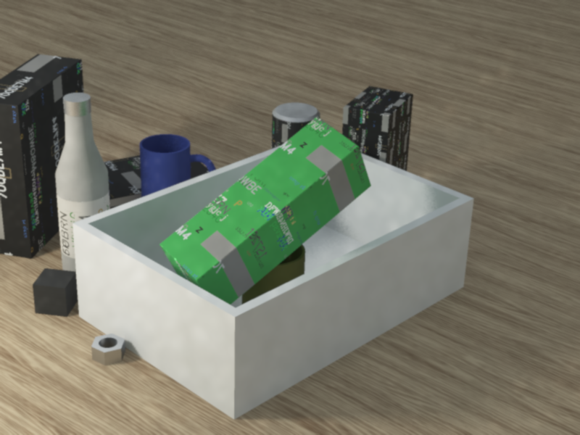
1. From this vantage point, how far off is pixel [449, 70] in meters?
2.034
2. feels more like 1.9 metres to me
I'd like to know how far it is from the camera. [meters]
2.034
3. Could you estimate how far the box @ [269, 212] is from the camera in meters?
1.119
